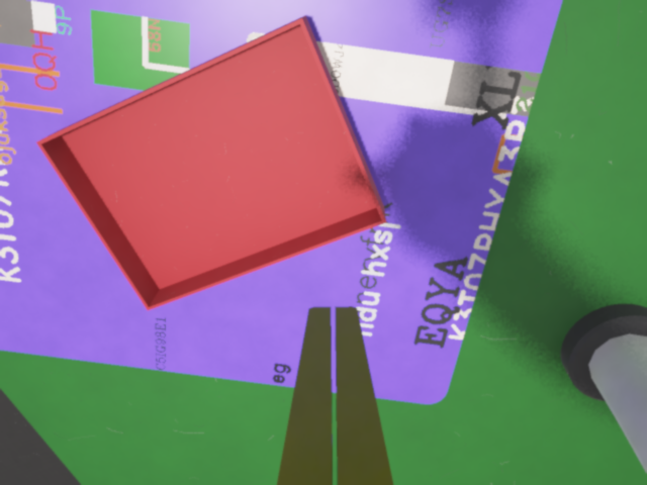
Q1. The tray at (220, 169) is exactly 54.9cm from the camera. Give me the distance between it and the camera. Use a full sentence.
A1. In camera coordinates, the tray at (220, 169) has a depth of 54.9cm.

